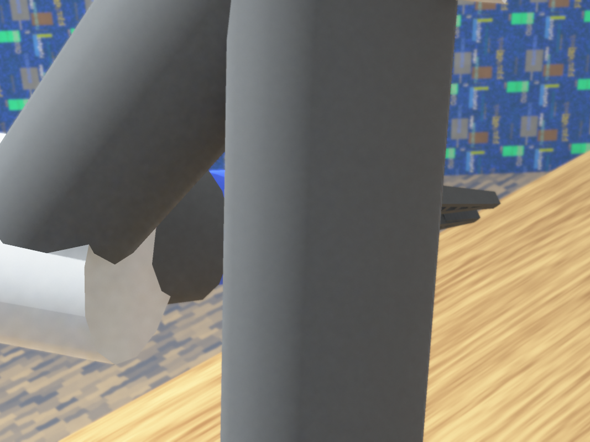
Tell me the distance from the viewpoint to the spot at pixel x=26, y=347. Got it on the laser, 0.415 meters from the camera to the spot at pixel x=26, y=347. 0.415 meters.
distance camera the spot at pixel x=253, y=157 0.289 meters.
